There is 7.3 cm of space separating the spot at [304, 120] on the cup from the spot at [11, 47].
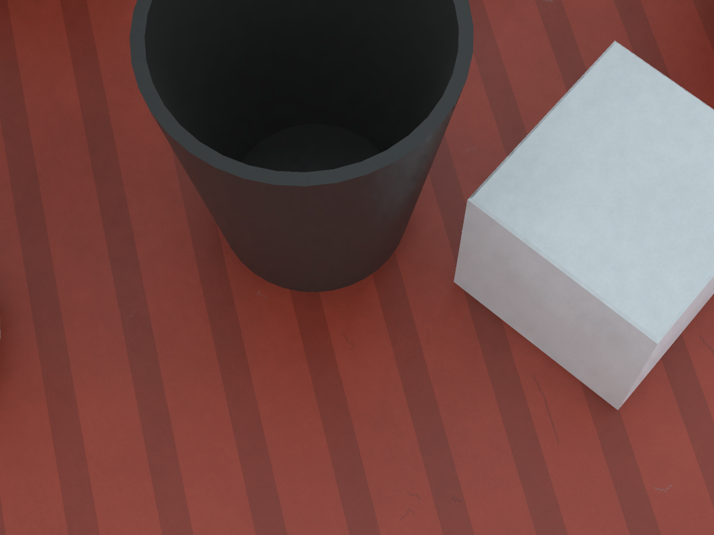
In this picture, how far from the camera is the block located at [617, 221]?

25.4 cm

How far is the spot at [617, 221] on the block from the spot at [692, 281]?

1.8 cm

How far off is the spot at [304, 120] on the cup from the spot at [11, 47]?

7.3 cm

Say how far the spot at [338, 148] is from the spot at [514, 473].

8.2 cm

